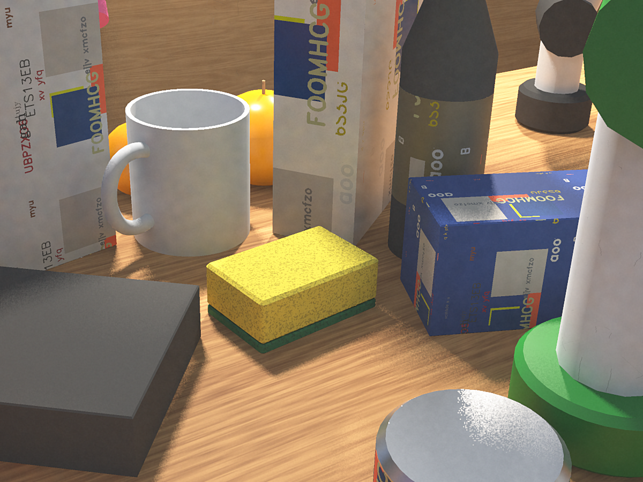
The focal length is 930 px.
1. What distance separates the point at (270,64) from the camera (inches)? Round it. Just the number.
46
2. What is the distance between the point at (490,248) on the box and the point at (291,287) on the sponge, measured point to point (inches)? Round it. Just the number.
4
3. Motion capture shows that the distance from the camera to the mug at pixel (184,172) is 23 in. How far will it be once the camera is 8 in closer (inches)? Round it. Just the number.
15
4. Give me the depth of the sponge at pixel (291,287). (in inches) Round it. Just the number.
20
